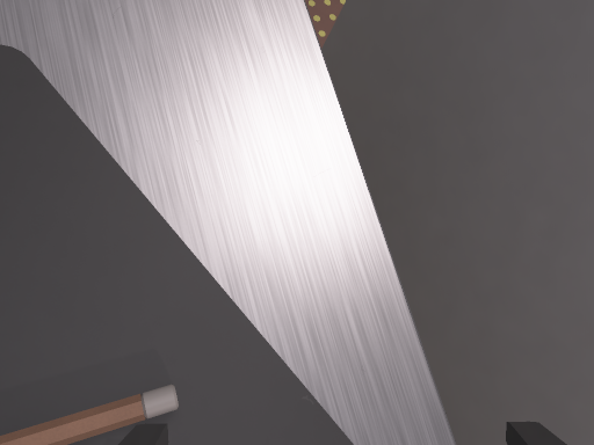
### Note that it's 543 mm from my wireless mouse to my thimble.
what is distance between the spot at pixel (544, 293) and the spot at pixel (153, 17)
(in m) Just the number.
0.46

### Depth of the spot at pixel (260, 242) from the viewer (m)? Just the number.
0.221

